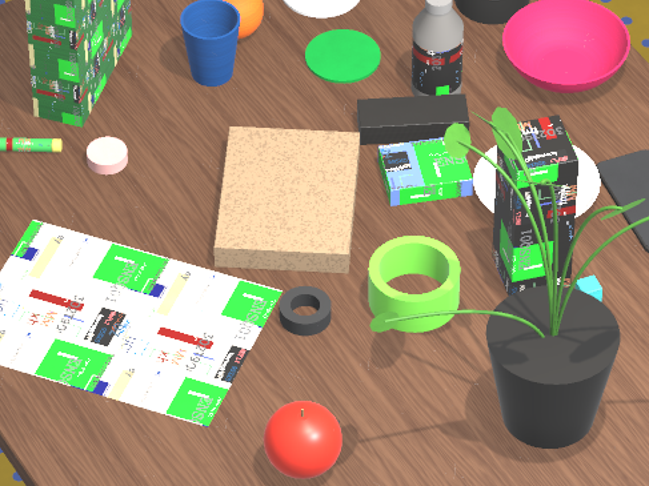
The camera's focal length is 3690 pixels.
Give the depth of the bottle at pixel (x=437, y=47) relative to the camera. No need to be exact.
about 14 feet
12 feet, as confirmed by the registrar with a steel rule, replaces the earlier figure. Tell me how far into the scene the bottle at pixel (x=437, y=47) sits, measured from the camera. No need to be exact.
12 feet
